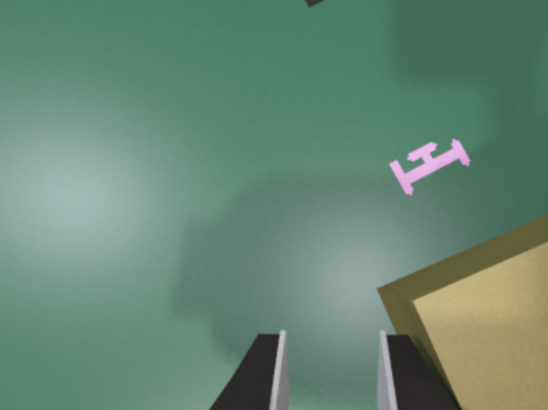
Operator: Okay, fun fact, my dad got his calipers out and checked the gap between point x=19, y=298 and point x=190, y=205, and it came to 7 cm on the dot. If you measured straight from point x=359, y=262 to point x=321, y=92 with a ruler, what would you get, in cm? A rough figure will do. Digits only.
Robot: 7
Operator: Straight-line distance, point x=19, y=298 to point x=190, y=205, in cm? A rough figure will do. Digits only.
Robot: 7
